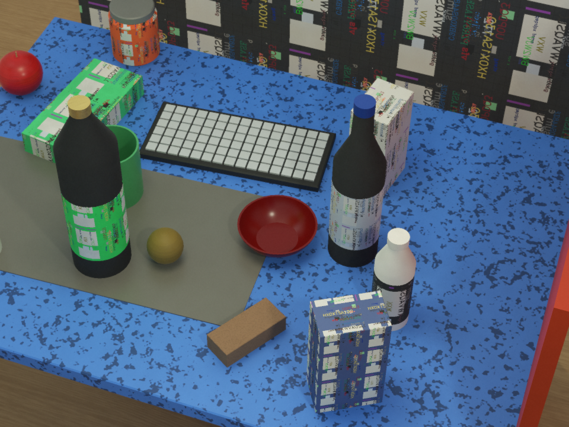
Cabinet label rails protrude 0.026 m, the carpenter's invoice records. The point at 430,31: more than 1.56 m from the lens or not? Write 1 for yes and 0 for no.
1
